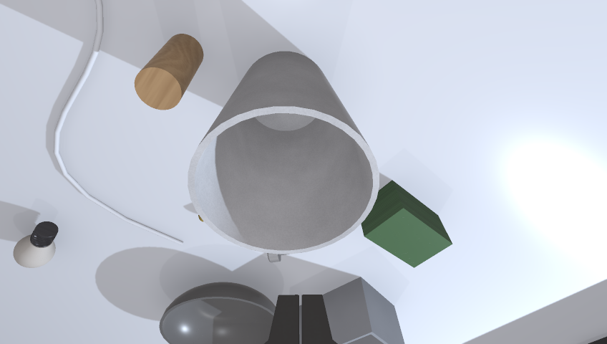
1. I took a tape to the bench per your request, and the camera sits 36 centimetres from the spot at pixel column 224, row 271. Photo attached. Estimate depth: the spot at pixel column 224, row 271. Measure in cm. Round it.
36
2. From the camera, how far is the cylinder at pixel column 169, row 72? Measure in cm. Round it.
17
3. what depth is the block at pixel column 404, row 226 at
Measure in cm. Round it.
28
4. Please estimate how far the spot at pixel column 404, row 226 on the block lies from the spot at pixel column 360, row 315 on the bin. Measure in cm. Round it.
12
